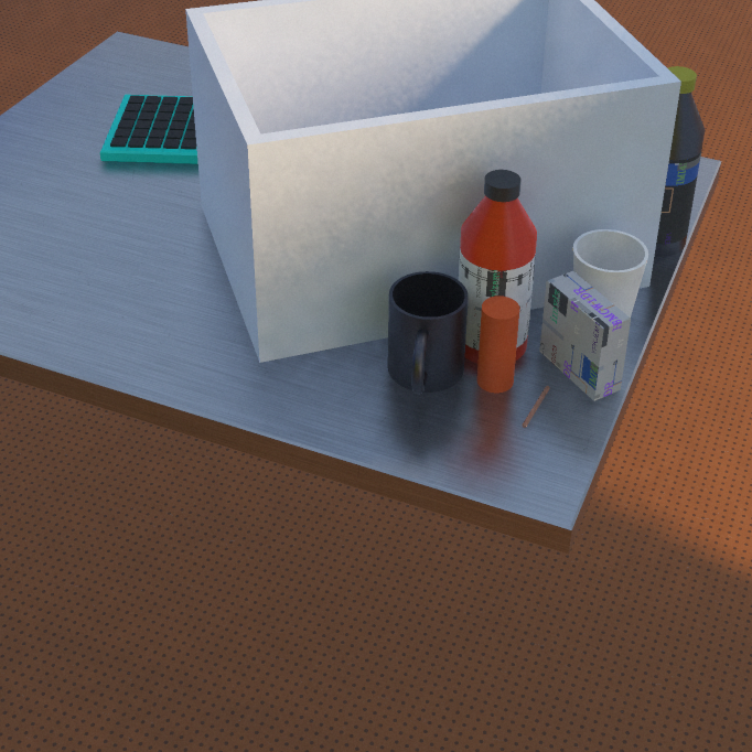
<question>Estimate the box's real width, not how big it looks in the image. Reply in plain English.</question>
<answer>That'd be about 0.088 m.</answer>
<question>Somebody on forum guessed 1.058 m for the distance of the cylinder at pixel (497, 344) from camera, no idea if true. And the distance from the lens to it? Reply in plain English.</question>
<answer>Depth: 1.085 m.</answer>
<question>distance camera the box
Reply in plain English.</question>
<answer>1.091 m or so.</answer>
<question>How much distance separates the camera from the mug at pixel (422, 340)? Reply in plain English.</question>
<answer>The camera is 1.061 m from the mug at pixel (422, 340).</answer>
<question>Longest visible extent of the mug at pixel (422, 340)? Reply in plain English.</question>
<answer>0.103 m or so.</answer>
